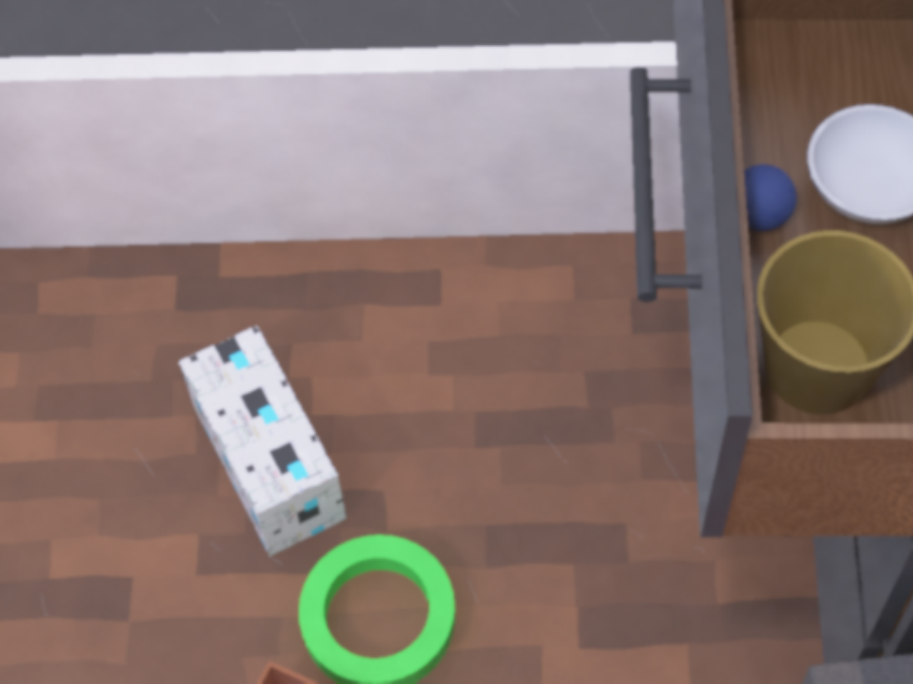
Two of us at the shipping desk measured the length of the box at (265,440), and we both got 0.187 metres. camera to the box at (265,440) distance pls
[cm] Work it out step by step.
True span ≈ 18.7 cm, as given
Endpoints: (216, 345), (313, 534)
Span in pixels = √((313 − 216)² + (534 − 345)²) = 212 px
Focal length ≈ 1830 px
Depth = focal length × true span / span in pixels = 1830 × 18.7 / 212 = 161.4 cm
